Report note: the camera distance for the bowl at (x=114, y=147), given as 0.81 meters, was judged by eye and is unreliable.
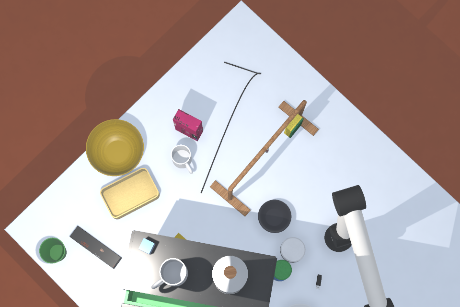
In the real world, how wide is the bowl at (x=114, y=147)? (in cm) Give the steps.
Distance from the camera ≈ 287.0 cm
Opposite edges: (86, 147), (143, 147)
Size in pixels = 143 - 86 = 57 px
Focal length ≈ 840 px
Real size = distance from the camera × size in pixels / focal length = 287.0 × 57 / 840 = 19.5 cm
